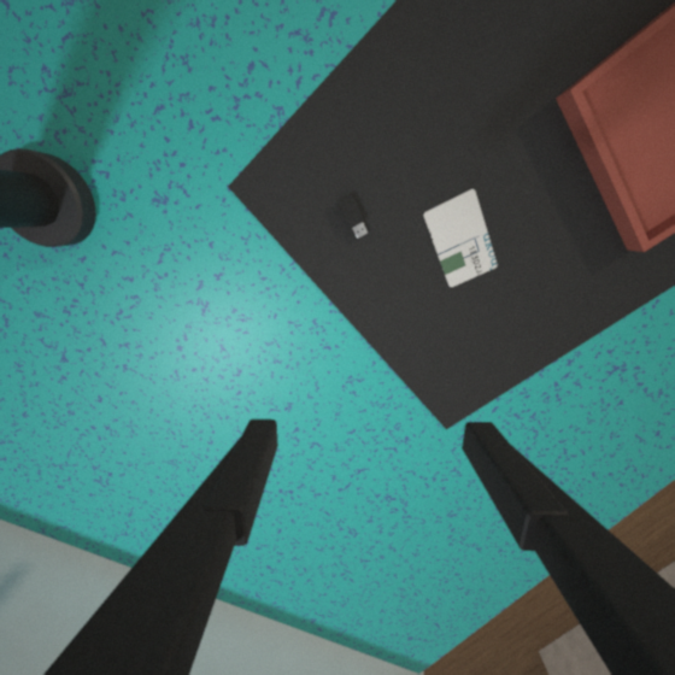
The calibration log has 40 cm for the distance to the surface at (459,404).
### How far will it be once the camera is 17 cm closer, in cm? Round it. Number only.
23

